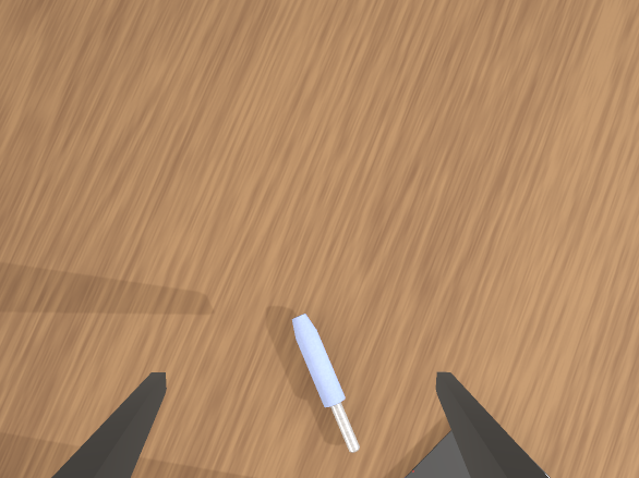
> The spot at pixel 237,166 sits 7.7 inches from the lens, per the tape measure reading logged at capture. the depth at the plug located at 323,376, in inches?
7.1 inches
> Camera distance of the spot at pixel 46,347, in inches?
7.4 inches
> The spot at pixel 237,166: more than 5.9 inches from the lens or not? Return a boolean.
True
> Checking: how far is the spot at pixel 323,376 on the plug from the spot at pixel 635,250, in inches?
4.9 inches
